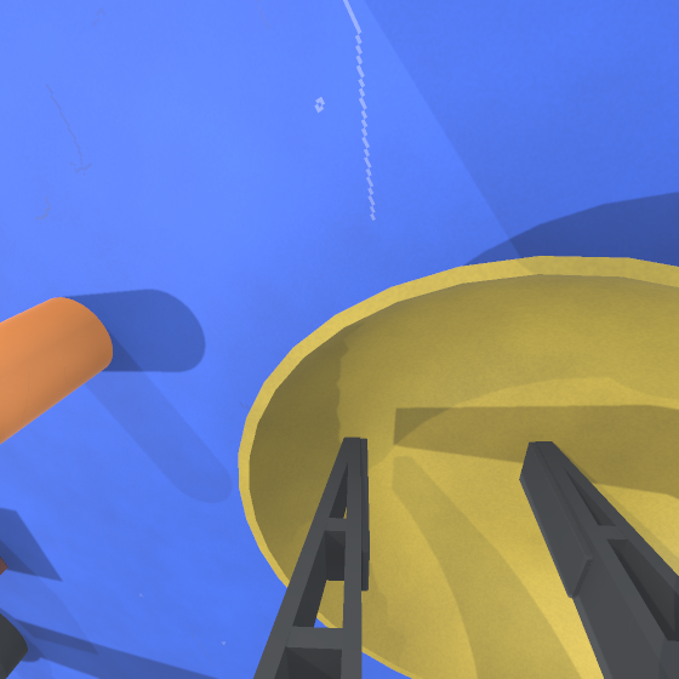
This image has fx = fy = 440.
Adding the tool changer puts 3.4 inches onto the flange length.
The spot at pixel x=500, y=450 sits 4.8 inches from the camera.
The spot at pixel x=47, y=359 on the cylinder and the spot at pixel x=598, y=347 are 5.7 inches apart.
